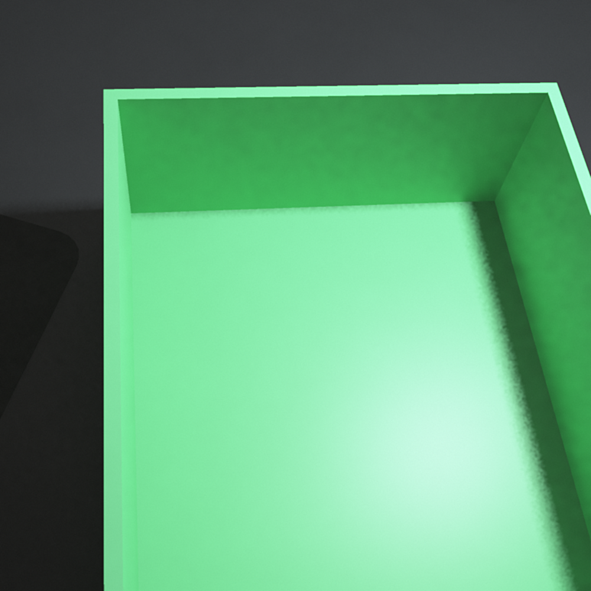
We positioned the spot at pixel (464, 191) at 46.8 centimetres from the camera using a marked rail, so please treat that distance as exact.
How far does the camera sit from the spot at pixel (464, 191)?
46.8 centimetres
